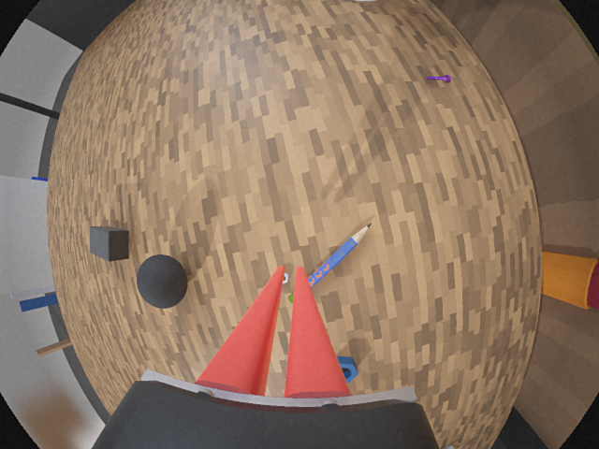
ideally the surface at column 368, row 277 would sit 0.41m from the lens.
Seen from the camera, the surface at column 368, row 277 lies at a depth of 0.18m.
